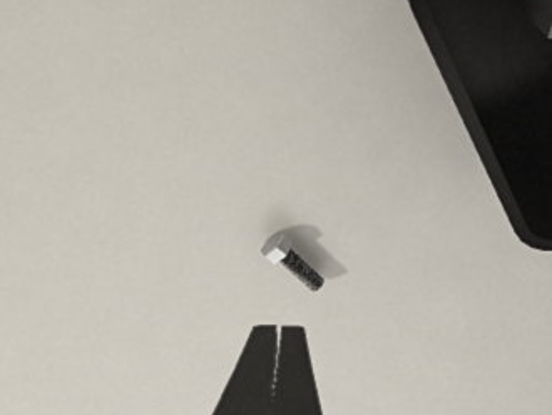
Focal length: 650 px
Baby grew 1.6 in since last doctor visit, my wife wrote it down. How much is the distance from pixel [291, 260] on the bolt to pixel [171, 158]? 2.7 in
